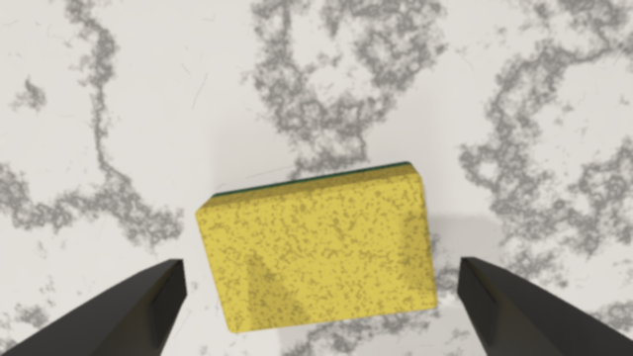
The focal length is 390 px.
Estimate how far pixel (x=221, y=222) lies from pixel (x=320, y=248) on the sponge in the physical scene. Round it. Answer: around 0.04 meters
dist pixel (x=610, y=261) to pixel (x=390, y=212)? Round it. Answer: around 0.12 meters
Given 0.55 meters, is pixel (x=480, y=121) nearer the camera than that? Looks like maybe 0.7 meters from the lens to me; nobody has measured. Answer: yes
